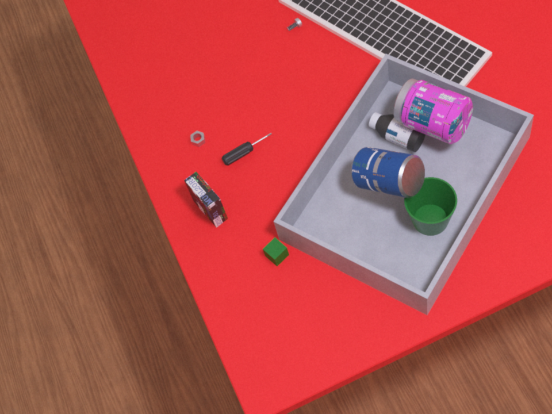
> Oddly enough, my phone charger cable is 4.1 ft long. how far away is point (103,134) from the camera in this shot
Around 9.2 ft
